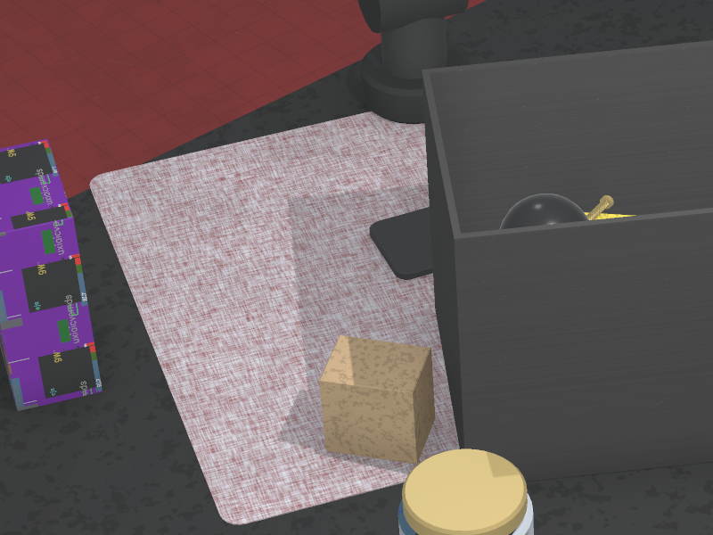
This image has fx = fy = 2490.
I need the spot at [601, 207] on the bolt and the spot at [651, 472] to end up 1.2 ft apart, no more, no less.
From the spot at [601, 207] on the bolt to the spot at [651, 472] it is 0.6 ft.
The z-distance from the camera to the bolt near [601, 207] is 5.9 ft.
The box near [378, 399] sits 5.7 ft from the camera.
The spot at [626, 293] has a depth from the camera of 5.4 ft.
